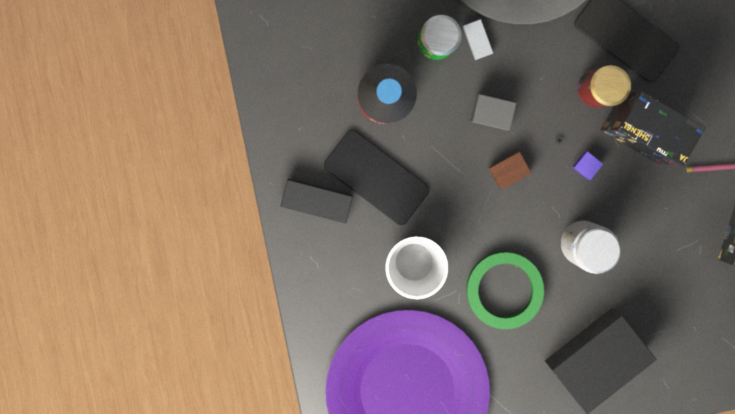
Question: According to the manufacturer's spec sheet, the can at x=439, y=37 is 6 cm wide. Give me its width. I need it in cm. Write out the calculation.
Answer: True span = 6.0 cm, as given
Answer: 6.0 cm
